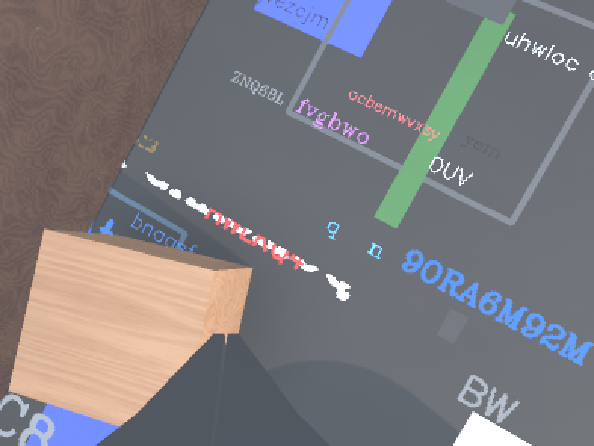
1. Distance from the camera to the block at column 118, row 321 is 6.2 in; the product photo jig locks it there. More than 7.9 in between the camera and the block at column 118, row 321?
No.
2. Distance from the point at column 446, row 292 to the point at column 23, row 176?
14.5 in.
